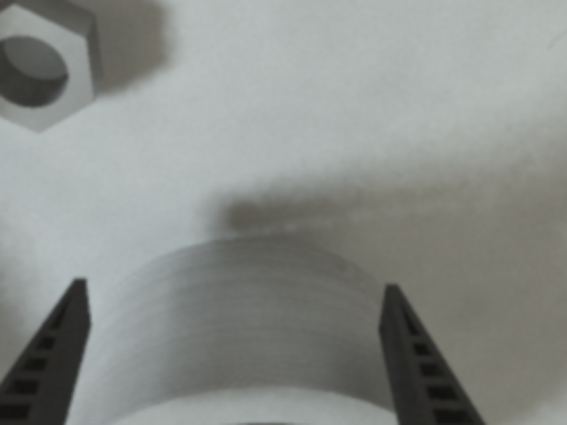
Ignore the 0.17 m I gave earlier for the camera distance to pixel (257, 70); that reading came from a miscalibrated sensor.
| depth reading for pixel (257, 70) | 0.151 m |
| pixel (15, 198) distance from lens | 0.168 m |
